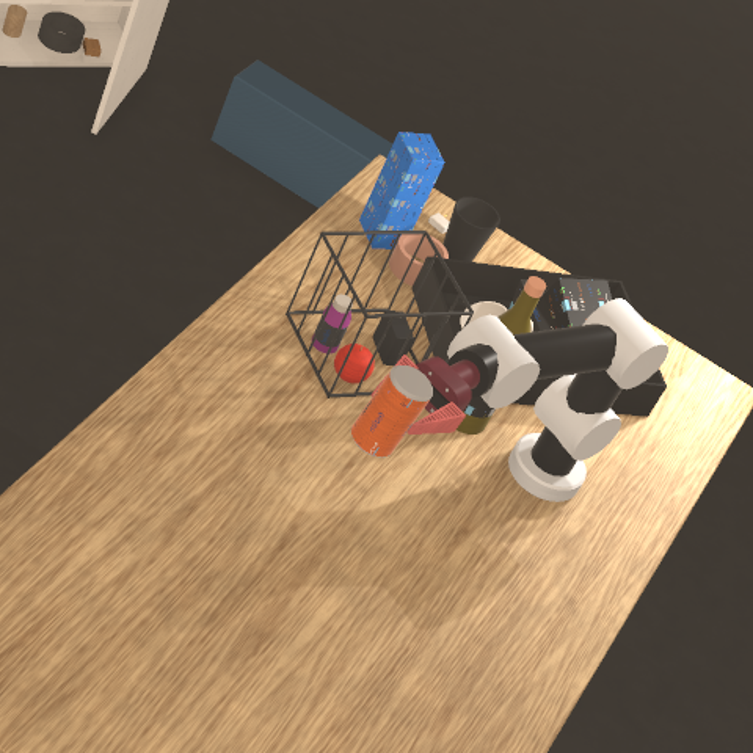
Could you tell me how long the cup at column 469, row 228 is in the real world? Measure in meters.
It comes to about 0.11 m.
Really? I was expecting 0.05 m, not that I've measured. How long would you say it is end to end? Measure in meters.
It comes to about 0.11 m.
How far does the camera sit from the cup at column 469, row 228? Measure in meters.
The cup at column 469, row 228 sits about 3.38 m away.
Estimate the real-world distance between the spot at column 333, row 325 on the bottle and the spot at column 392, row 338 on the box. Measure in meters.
Estimated: 0.11 m.
